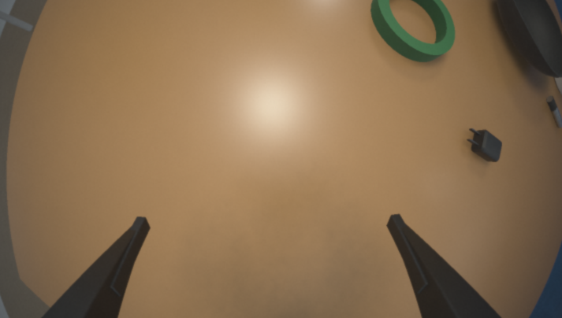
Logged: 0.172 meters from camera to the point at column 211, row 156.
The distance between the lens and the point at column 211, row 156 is 0.172 meters.
